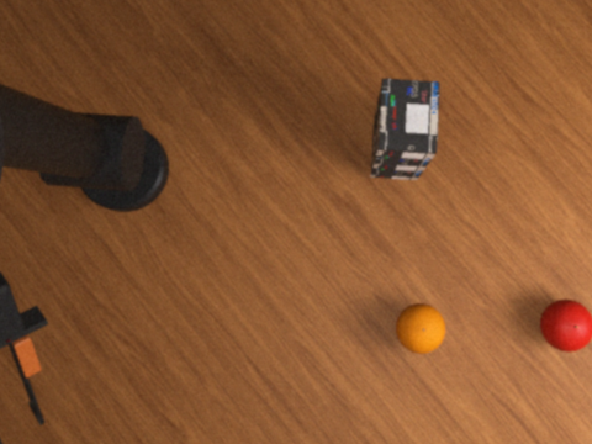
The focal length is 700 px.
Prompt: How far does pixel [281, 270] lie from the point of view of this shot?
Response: About 902 mm

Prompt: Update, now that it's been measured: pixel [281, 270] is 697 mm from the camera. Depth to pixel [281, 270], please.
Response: 697 mm

